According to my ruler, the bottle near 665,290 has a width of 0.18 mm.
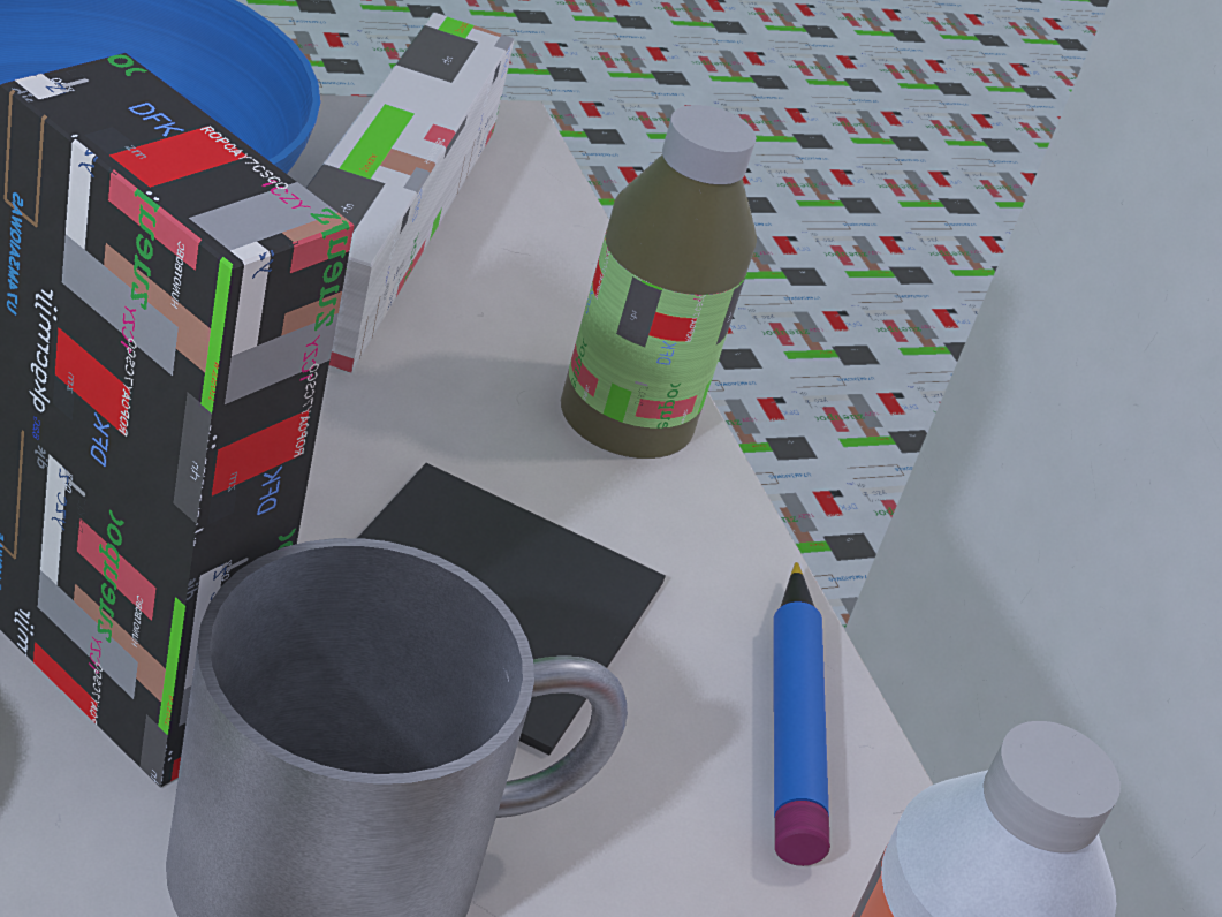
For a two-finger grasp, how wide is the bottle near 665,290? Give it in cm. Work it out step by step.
0.18 mm can't be right, so I'll go by the picture.
Depth ≈ 68.7 cm
Edge pixels: (598, 261), (737, 300)
Apparent size = √((737 − 598)² + (300 − 261)²) = 144 px
Focal length ≈ 1940 px
Real size = depth × apparent size / focal length = 68.7 × 144 / 1940 = 5.1 cm
